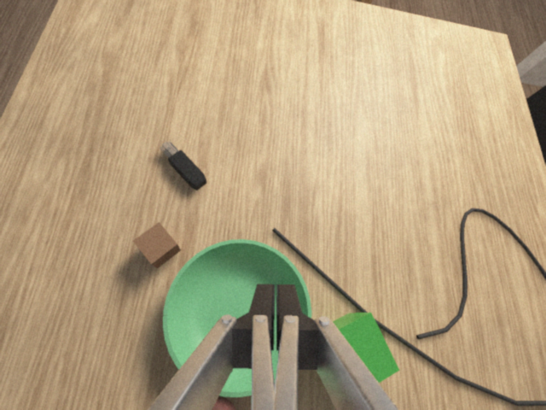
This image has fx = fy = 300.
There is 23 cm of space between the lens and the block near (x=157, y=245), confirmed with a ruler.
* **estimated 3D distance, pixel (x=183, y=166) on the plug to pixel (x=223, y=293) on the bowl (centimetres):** 12
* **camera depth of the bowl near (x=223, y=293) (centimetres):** 24
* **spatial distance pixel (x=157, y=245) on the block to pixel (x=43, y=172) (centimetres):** 13
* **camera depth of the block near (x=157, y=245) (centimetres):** 23
